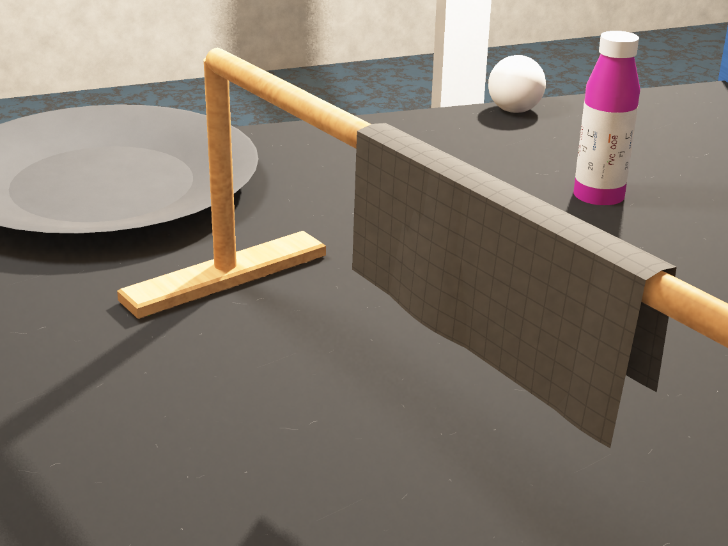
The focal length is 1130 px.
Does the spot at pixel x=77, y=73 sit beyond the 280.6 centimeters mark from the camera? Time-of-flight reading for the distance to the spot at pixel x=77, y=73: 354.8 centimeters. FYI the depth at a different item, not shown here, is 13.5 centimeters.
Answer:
Yes.
